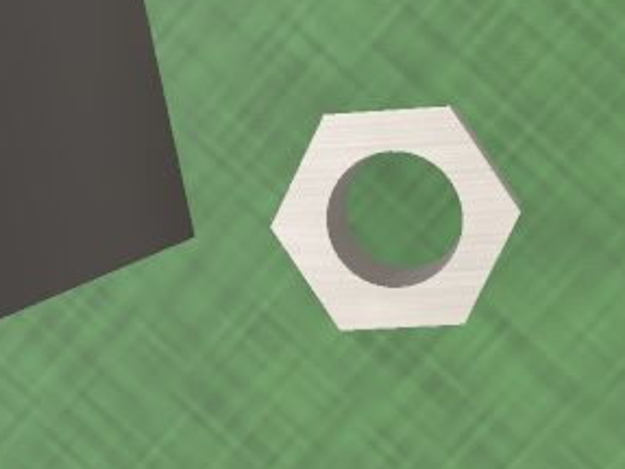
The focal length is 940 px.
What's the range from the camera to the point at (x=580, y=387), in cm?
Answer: 18.3 cm.
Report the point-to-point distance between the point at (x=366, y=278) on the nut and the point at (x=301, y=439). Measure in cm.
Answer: 4.4 cm.
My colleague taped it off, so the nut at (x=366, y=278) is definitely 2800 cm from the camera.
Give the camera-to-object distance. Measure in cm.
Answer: About 17 cm, going by the photo. Is 2800 cm a typo?
